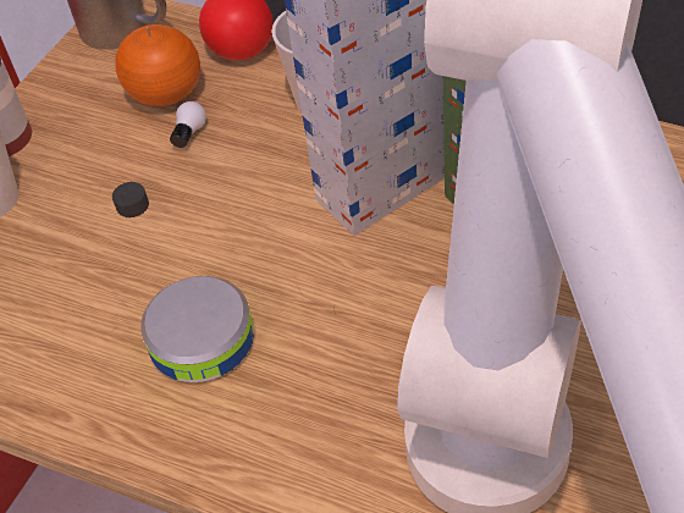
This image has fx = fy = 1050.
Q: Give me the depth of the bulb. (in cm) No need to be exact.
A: 99
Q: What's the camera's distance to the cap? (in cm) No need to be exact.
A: 94
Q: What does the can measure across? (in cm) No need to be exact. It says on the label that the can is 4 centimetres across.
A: 4
